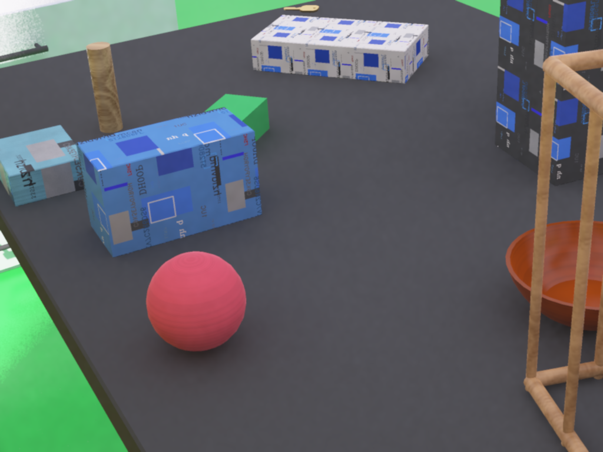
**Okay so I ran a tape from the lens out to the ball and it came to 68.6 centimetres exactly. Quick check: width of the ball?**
6.9 centimetres.

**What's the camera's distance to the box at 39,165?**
94.6 centimetres.

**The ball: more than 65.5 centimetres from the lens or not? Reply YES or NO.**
YES.

